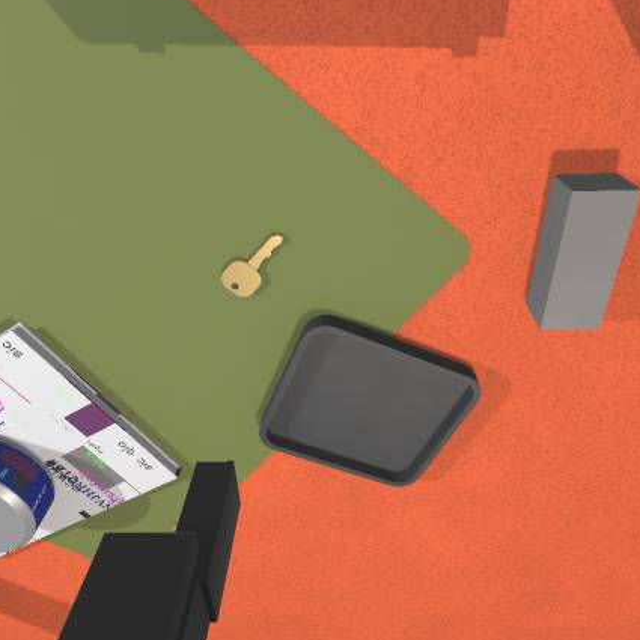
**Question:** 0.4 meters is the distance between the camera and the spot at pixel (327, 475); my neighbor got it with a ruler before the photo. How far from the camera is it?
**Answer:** It's 0.4 meters, as stated.

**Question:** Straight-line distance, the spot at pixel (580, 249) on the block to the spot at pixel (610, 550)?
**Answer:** Straight line: 0.324 meters.

